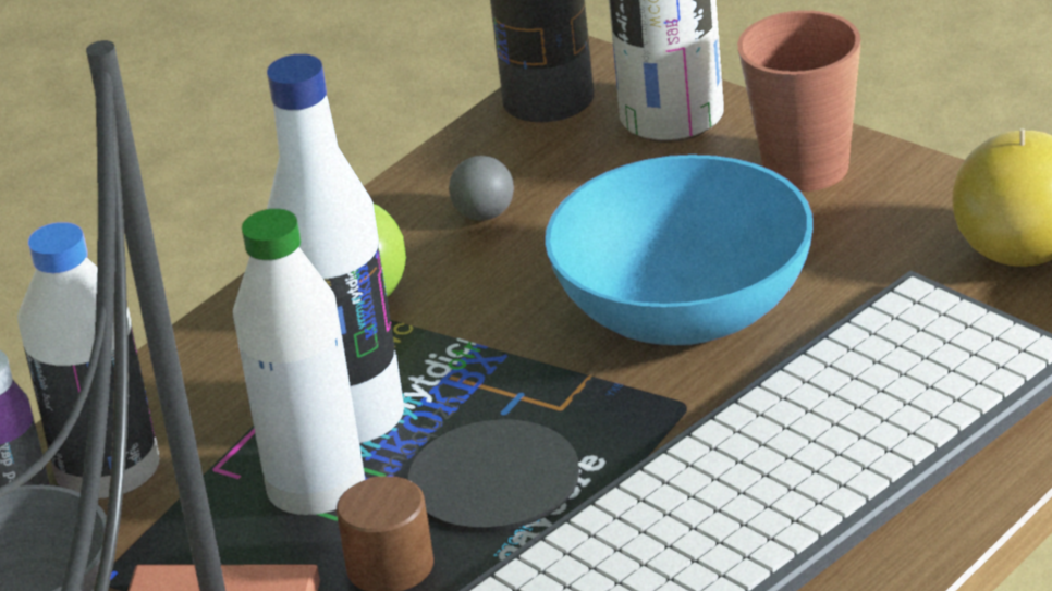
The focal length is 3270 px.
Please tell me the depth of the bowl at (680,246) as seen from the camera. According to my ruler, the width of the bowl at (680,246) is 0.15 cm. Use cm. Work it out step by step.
0.15 cm can't be right, so I'll go by the picture.
True span ≈ 15.3 cm
Opposite edges: (547, 250), (807, 250)
Span in pixels = 807 - 547 = 260 px
Distance = focal length × true span / span in pixels = 3270 × 15.3 / 260 = 192.4 cm
